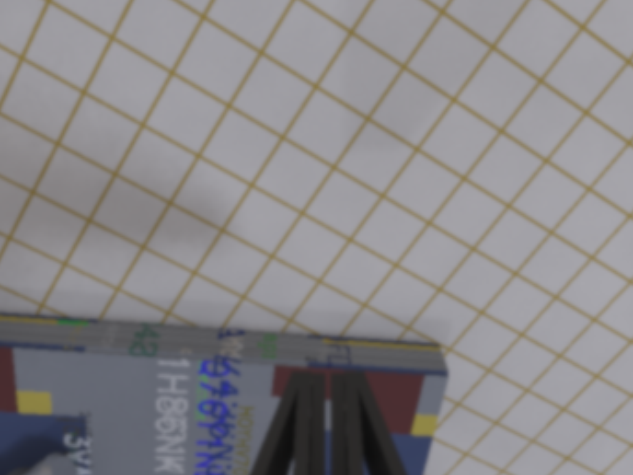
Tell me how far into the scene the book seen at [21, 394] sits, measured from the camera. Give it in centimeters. 15.2 cm.
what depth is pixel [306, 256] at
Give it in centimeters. 15 cm.
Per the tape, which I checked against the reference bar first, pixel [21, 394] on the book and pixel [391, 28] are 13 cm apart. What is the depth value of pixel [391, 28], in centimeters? 12.4 cm.
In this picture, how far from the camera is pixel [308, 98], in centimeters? 13.1 cm.
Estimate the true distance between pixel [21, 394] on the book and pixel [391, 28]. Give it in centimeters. 13 cm.
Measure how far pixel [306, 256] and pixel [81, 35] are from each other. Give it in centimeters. 7.5 cm.
